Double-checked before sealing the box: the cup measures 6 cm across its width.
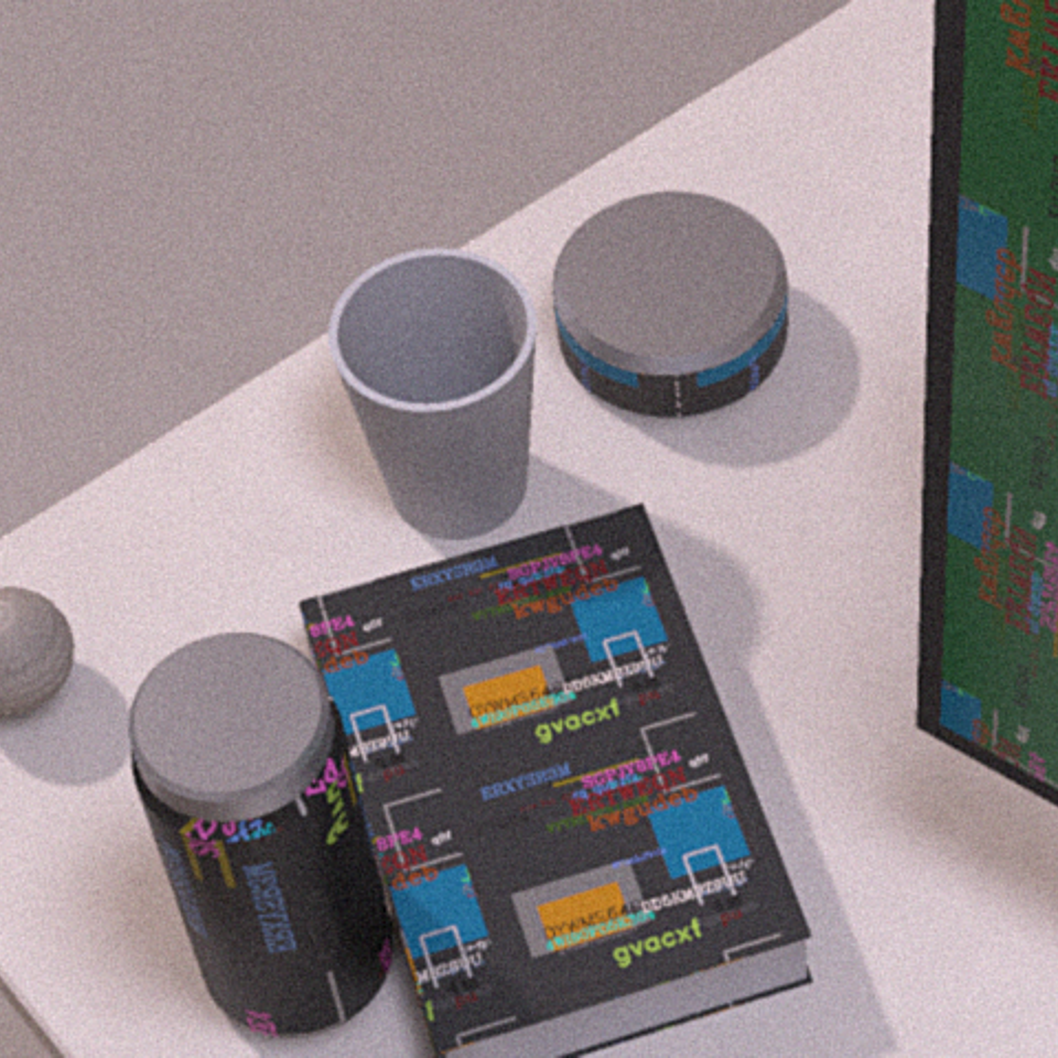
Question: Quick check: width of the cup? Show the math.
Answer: True span = 6.0 cm (as stated)
Answer: 6.0 cm
